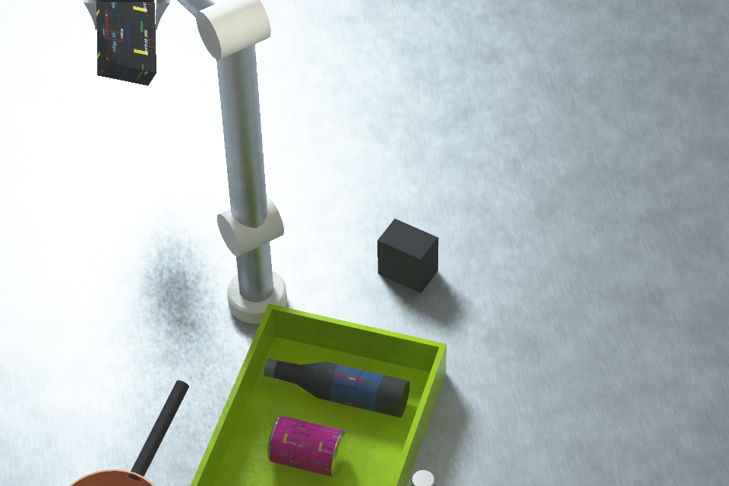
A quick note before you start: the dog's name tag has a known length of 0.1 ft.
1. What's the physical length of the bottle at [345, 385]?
Approx. 0.8 ft
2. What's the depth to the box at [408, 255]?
Approx. 11.2 ft
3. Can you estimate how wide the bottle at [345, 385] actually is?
Approx. 0.2 ft
